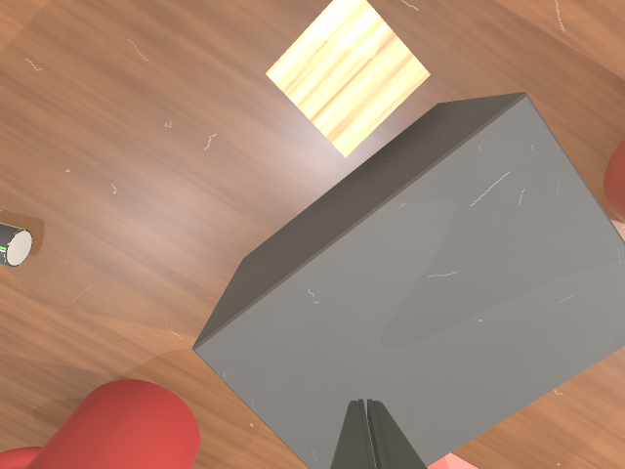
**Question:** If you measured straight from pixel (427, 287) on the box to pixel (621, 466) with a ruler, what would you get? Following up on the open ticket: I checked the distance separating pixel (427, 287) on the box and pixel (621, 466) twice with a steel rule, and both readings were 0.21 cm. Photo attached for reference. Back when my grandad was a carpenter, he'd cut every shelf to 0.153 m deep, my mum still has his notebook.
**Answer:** It looks closer to 0.21 m, so I'd double-check that 0.21 cm.

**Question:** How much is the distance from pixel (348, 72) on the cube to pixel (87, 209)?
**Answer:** That's roughly 0.138 m.

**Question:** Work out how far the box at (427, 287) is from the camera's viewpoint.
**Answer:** It's roughly 0.118 m from the lens.

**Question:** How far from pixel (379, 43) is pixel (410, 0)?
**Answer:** 0.049 m

